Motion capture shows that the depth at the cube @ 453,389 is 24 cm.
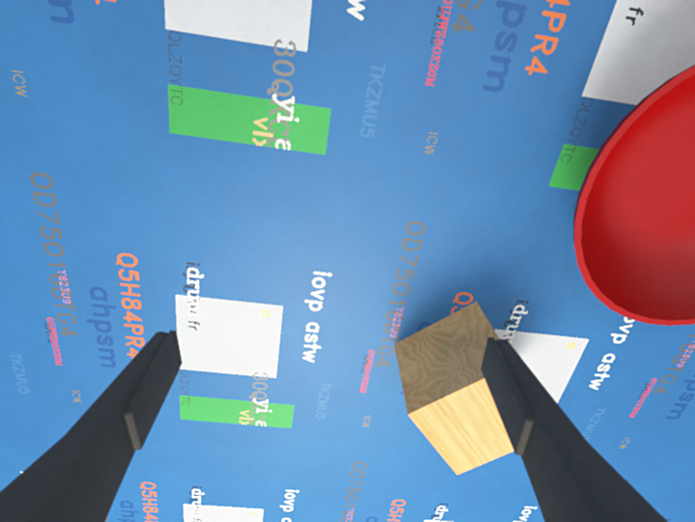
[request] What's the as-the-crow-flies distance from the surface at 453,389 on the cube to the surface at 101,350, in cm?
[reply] 23
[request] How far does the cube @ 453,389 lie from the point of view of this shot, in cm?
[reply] 24
